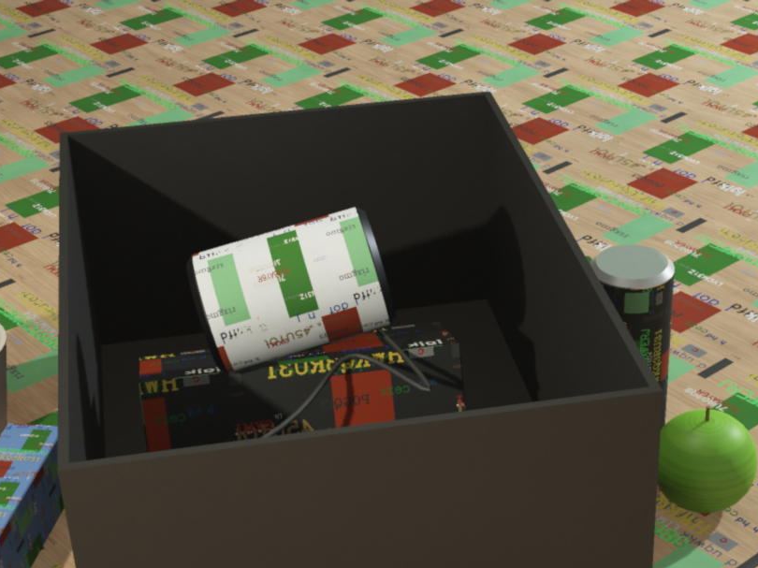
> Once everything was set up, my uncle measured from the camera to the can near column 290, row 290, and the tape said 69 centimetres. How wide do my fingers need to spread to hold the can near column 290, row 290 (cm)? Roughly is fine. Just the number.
5
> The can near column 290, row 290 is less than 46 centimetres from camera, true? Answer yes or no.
no
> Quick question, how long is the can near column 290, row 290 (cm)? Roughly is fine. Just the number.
8
